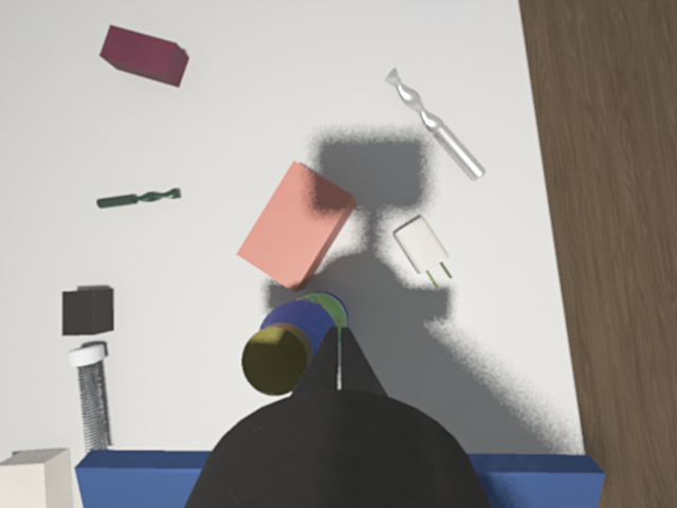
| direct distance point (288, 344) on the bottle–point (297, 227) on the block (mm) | 117 |
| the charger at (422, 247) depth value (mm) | 248 |
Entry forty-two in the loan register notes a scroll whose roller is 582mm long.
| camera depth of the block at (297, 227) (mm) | 244 |
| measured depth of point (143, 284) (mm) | 294 |
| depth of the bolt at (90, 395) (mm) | 275 |
